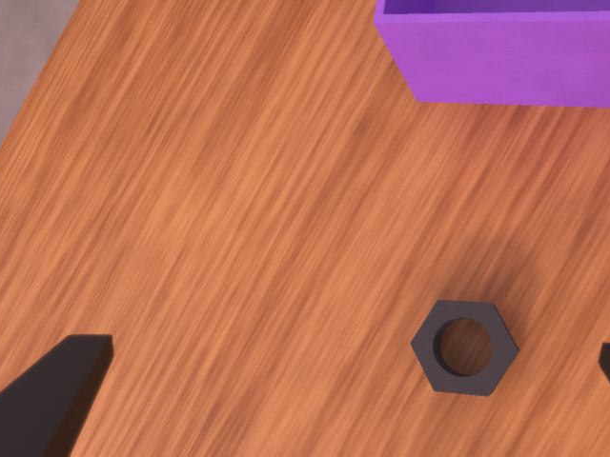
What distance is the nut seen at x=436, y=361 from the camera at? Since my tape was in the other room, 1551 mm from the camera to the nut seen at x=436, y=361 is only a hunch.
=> 234 mm
